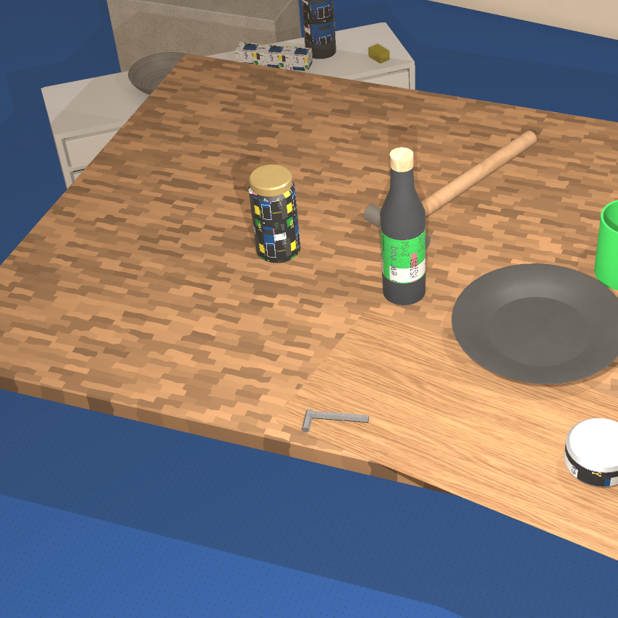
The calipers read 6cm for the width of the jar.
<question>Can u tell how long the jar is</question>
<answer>13cm end to end.</answer>
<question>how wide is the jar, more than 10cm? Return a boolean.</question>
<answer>False</answer>
